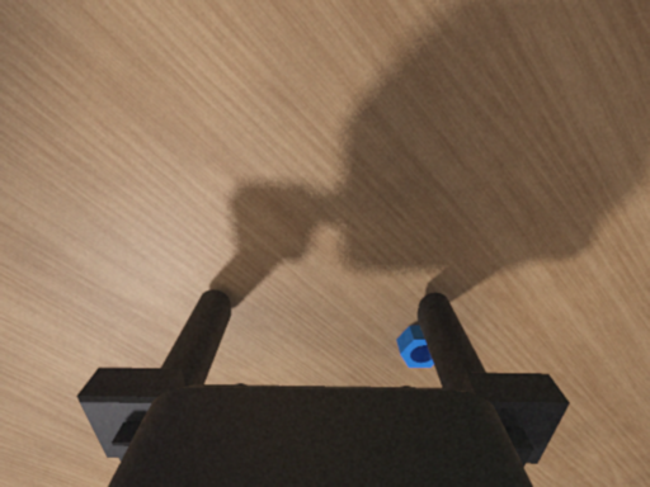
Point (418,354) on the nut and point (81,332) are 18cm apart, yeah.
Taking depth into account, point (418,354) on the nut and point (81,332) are 18cm apart.
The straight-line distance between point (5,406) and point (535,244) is 31.5cm.
